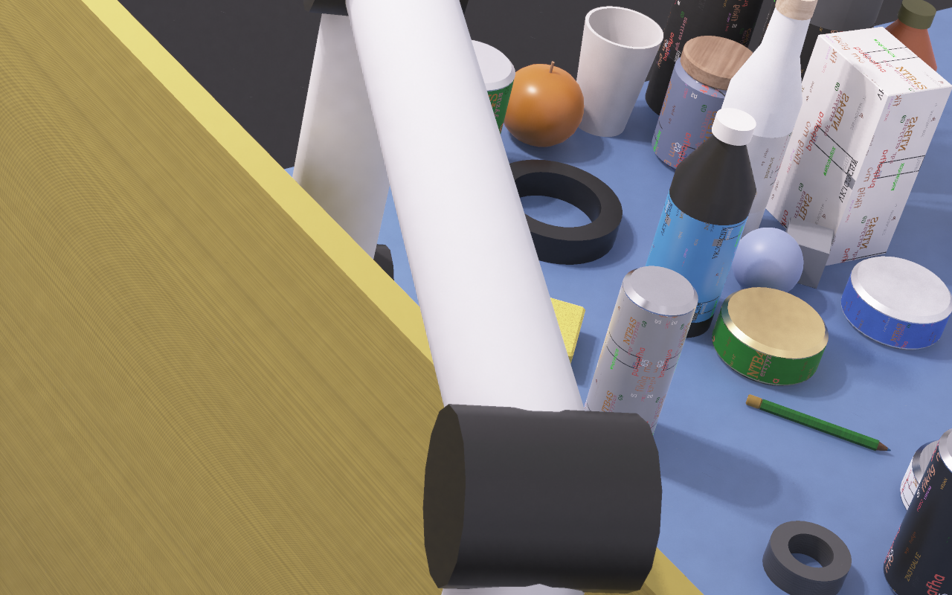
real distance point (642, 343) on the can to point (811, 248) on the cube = 0.3 m.
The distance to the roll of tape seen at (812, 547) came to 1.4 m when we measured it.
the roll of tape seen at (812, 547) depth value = 1.4 m.
